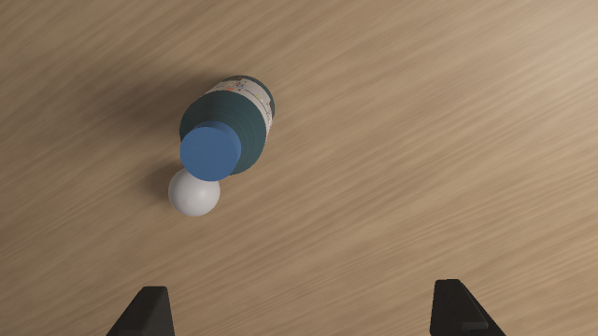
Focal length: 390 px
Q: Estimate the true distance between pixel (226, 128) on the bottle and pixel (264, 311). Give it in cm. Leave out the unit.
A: 23.4
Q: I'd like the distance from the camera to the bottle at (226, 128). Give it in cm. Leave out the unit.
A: 20.6
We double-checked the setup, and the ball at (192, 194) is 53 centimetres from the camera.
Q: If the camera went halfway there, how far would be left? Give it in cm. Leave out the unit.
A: 26.5
